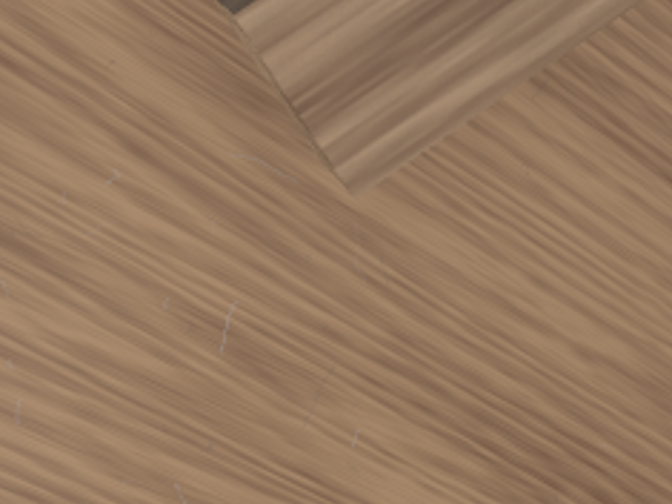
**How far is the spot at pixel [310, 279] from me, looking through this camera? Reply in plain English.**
Estimated at 27.2 centimetres.

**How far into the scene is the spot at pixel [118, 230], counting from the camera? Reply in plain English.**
Around 25.7 centimetres.

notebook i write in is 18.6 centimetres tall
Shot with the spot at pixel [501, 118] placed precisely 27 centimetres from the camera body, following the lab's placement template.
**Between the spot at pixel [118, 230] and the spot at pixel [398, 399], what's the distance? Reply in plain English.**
Straight line: 8.3 centimetres.

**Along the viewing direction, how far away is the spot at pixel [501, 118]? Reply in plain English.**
27 centimetres from the camera.

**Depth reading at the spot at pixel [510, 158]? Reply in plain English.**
That's 27.4 centimetres.

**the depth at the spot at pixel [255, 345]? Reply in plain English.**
Depth: 27.4 centimetres.

